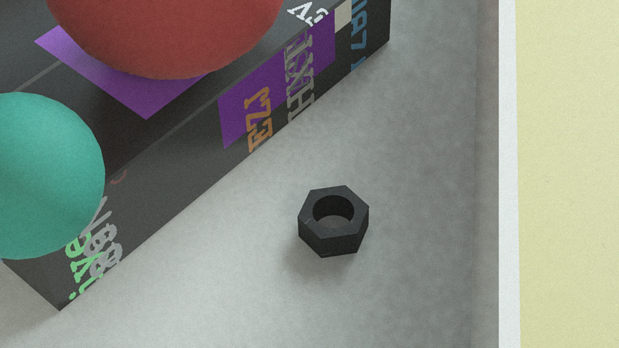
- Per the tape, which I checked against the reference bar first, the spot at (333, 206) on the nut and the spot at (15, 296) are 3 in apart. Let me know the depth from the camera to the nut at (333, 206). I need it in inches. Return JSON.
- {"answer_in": 9.8}
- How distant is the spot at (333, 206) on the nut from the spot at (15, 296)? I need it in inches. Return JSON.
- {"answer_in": 3}
